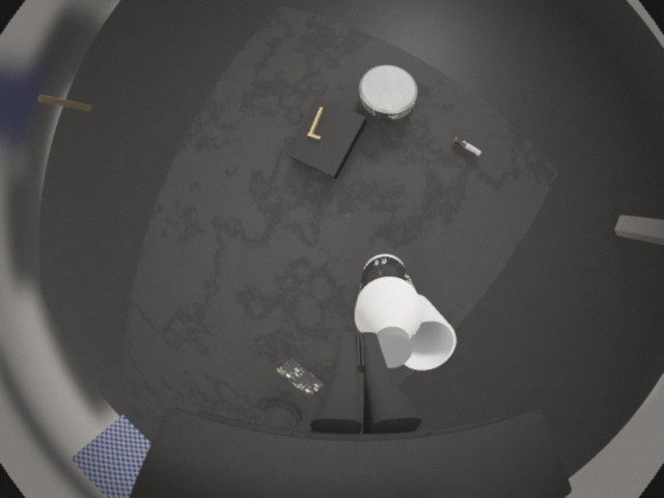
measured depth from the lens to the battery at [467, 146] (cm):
30.7
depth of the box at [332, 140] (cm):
32.7
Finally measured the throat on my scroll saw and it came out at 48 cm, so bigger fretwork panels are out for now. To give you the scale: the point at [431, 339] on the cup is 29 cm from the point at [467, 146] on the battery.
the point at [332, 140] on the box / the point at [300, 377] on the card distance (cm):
42.4
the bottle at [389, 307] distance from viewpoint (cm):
20
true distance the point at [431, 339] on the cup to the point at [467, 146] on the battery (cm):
29
